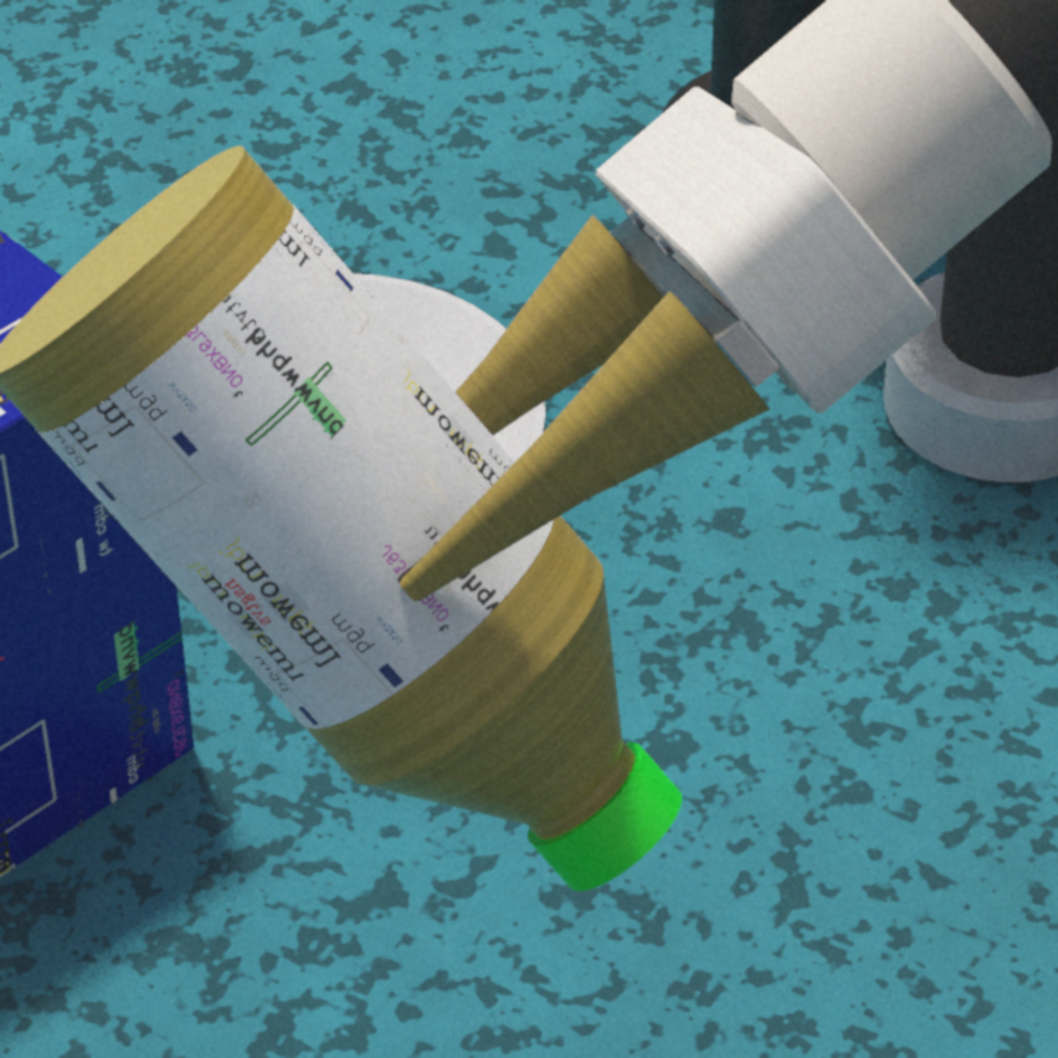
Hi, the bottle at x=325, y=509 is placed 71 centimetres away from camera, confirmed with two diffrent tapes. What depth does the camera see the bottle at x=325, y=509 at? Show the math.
Distance from the camera = 71.0 cm (your figure)
So the depth is 71.0 cm.
